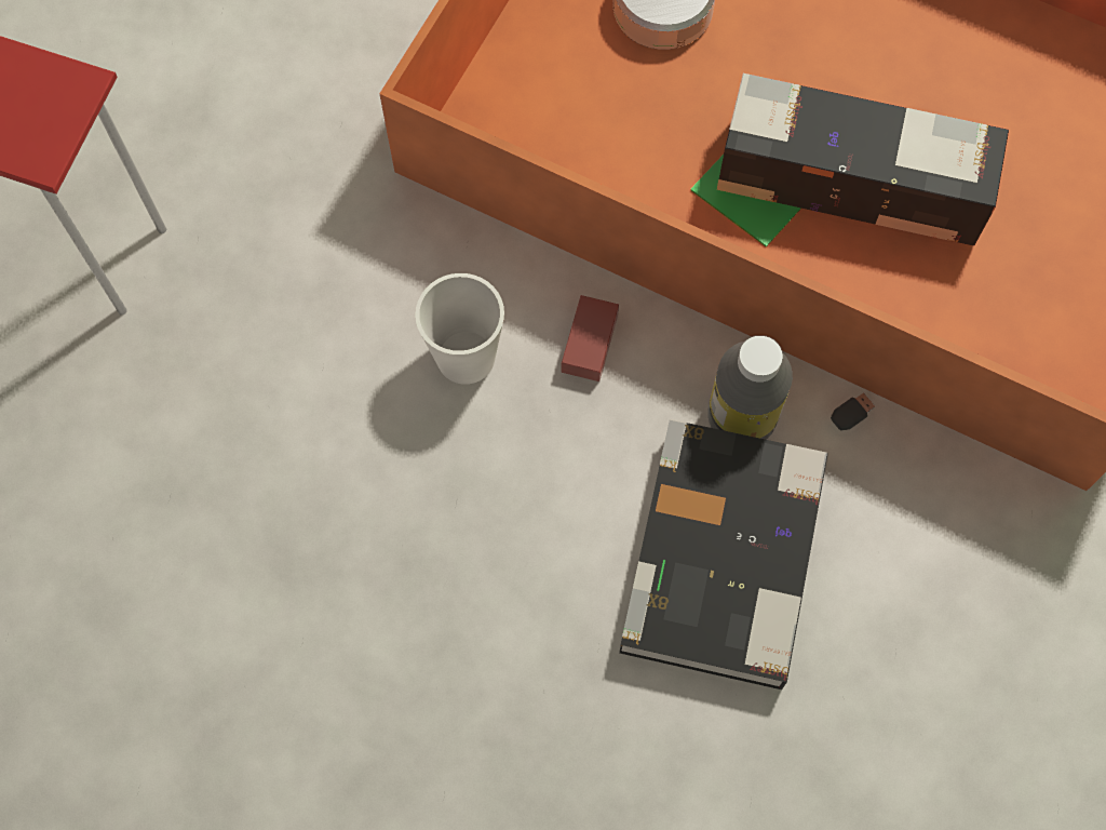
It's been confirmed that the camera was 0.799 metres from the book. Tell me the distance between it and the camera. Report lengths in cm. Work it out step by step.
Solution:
Distance from the camera = 79.9 cm (given)
So the depth is 79.9 cm.
